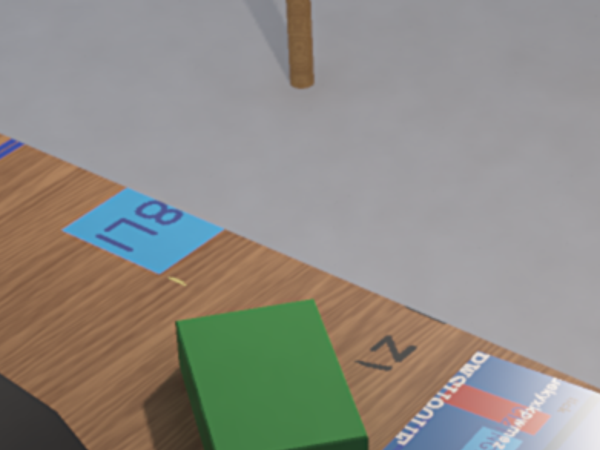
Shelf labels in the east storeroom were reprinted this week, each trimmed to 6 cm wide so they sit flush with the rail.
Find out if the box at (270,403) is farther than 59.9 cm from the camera Yes
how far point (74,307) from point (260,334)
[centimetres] That's roughly 9.7 cm.
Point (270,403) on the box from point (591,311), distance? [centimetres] Estimated: 131 cm.
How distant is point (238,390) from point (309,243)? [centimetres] My estimate is 138.8 cm.
